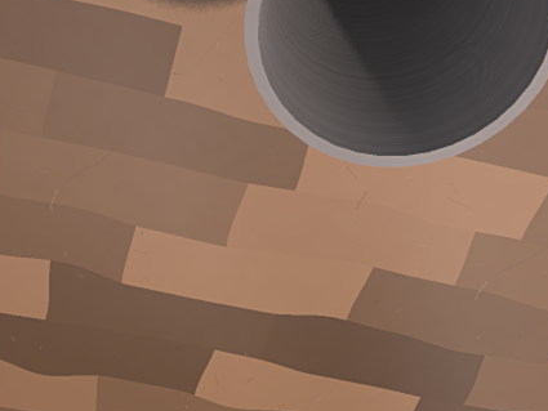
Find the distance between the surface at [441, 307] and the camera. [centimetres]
40

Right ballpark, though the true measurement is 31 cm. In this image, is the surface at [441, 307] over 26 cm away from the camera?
Yes.

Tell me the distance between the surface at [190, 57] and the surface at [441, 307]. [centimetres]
11

